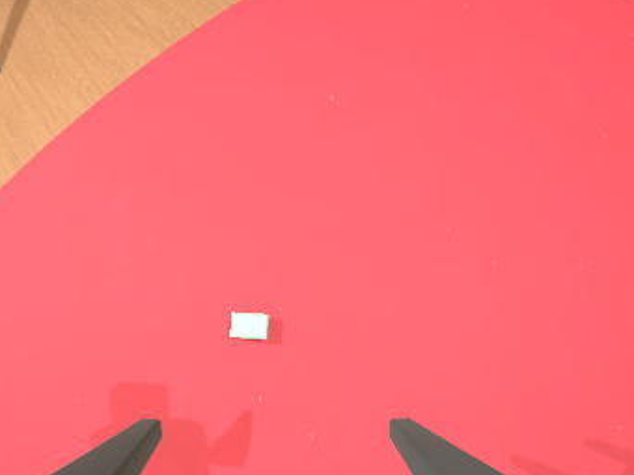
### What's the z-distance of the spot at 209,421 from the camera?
37.9 centimetres

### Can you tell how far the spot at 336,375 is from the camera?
39.4 centimetres

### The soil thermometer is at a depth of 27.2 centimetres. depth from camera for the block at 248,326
38.5 centimetres

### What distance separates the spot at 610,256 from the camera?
43.3 centimetres

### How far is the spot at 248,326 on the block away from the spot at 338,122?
22.7 centimetres

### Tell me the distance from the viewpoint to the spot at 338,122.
45.8 centimetres

